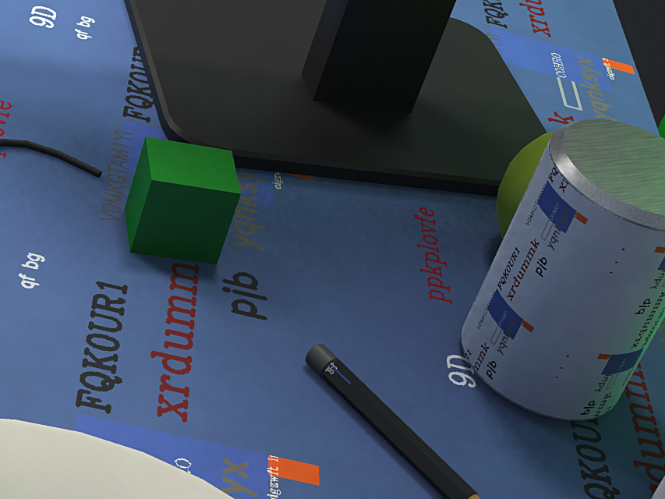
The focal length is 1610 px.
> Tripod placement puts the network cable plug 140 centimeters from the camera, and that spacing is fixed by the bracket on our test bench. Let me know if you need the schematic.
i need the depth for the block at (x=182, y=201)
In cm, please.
Roughly 66.9 centimeters.
